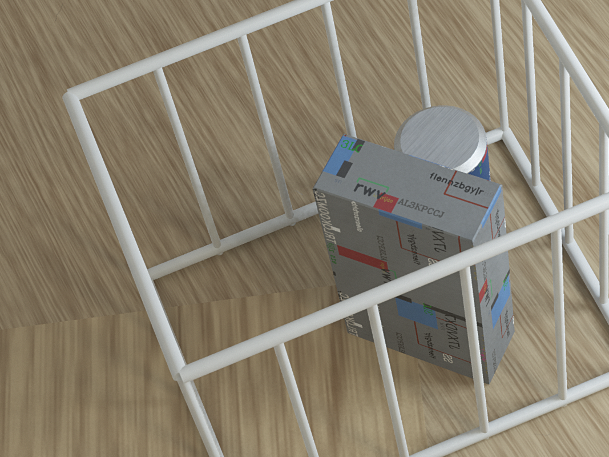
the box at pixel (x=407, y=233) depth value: 96 centimeters
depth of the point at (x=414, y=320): 104.4 centimeters
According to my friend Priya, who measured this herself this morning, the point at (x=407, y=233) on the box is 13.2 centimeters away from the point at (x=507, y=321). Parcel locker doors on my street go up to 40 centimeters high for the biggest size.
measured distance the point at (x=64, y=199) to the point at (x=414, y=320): 27.8 centimeters
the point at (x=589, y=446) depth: 103.8 centimeters
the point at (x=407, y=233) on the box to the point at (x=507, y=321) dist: 13.2 centimeters
